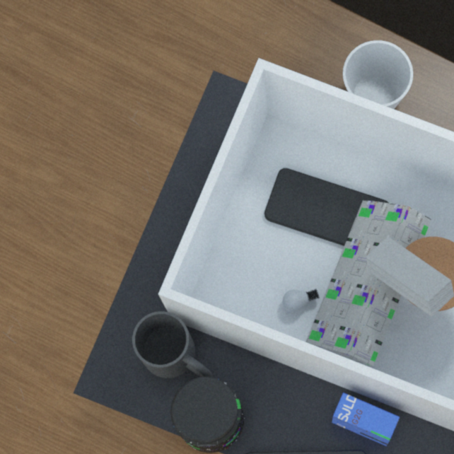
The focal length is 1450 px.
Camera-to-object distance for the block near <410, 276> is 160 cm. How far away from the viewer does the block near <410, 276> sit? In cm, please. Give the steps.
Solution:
Depth ≈ 160.0 cm (as stated)
There's nothing to calculate: the depth is 160.0 cm.
